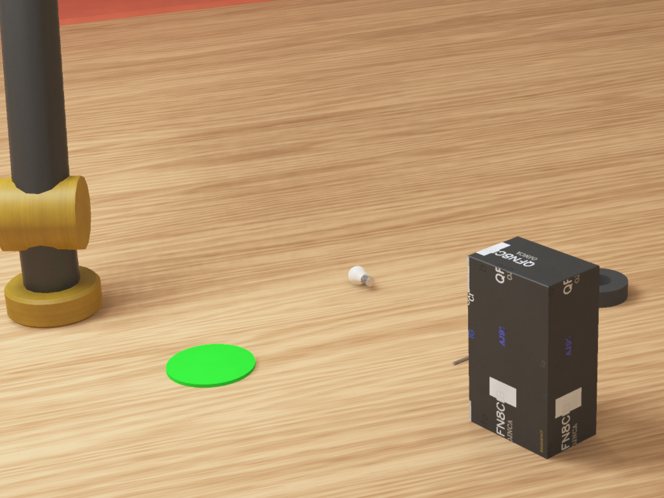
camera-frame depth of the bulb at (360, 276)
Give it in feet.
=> approx. 5.8 feet
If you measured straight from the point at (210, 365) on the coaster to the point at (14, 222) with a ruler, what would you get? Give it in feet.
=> approx. 0.9 feet
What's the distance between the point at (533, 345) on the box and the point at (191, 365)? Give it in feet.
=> approx. 1.3 feet
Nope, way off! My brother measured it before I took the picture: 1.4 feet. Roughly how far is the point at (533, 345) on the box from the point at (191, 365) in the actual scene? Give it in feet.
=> 1.4 feet
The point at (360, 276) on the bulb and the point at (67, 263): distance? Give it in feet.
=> approx. 1.2 feet
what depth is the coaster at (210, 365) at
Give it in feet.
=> approx. 5.5 feet
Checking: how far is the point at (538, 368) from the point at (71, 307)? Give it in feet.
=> approx. 2 feet
